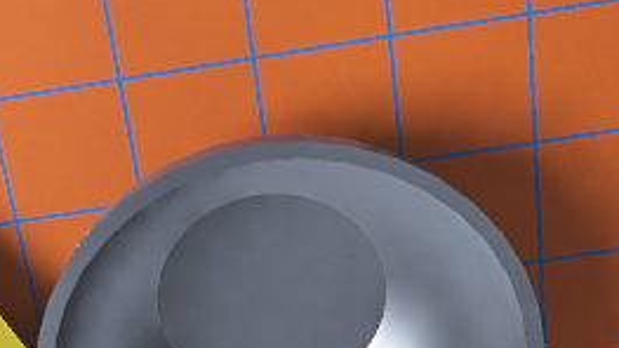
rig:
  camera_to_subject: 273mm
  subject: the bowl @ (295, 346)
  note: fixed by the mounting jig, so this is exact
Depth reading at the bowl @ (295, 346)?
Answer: 273mm
